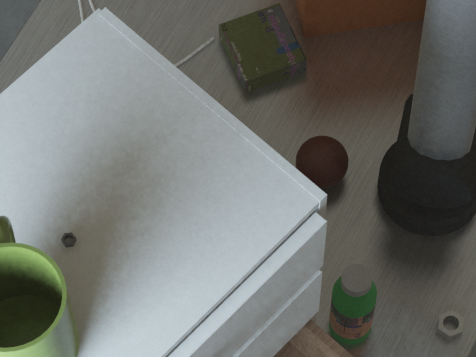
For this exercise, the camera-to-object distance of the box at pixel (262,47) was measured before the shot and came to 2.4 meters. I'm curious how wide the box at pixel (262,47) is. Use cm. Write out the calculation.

Distance ≈ 240.0 cm (your figure)
Edge pixels: (229, 59), (294, 35)
Size in the image = √((294 - 229)² + (59 - 35)²) = 69 px
Focal length ≈ 1760 px
Real size = distance · size in the image / focal length = 240.0 · 69 / 1760 = 9.4 cm
